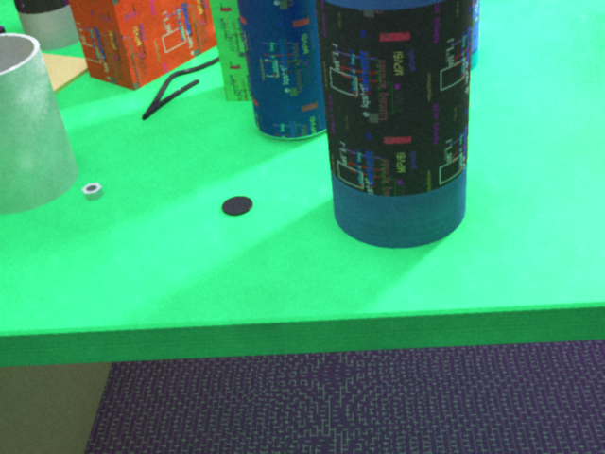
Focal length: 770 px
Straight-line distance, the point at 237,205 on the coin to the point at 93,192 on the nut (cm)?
11 centimetres.
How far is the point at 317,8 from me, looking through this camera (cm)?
42.9 centimetres.
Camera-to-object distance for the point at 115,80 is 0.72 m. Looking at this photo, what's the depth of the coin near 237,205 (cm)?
54 centimetres.
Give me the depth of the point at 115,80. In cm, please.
72 centimetres.
